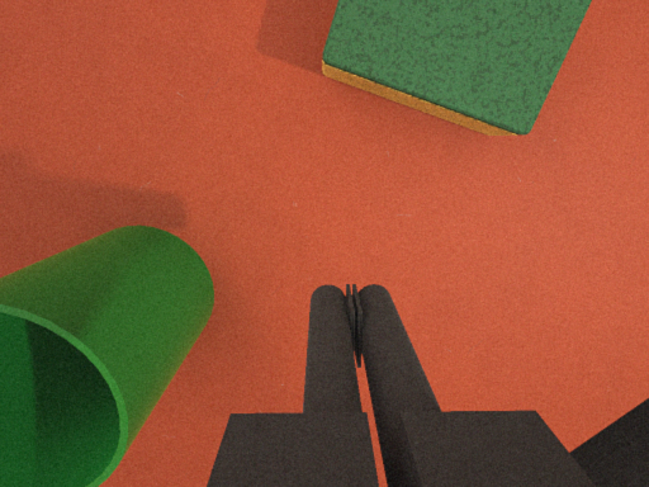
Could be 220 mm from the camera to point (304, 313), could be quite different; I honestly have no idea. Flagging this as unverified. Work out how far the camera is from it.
244 mm
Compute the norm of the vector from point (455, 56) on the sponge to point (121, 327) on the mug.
186 mm
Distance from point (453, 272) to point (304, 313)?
103 mm
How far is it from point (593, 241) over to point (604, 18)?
129 mm
